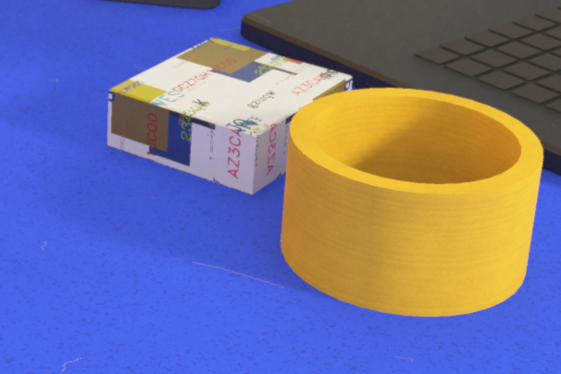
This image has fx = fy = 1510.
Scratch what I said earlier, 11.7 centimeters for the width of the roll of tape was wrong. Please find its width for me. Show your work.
Distance ~ 54.2 cm
Opposite edges: (285, 184), (533, 220)
Apparent size = sqrt((533 - 285)**2 + (220 - 184)**2) = 251 px
Physical size = distance * apparent size / focal length = 54.2 * 251 / 1510 = 9.0 cm
